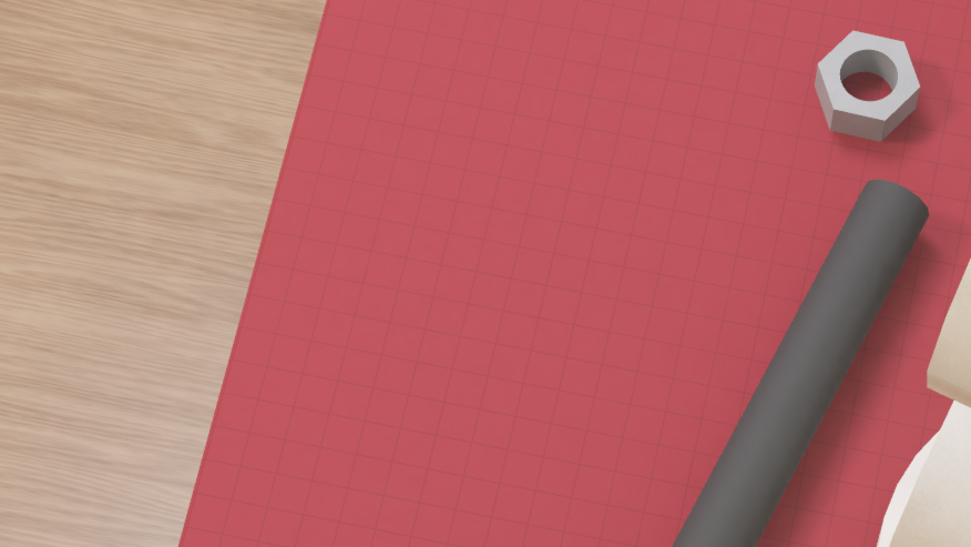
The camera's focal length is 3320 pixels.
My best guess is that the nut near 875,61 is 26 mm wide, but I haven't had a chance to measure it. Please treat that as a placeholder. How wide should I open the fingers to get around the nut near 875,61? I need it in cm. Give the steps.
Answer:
Distance ≈ 117.2 cm
Opposite edges: (816, 75), (917, 97)
Size in pixels = √((917 − 816)² + (97 − 75)²) = 103 px
Physical size = distance × size in pixels ÷ focal length = 117.2 × 103 ÷ 3320 = 3.6 cm
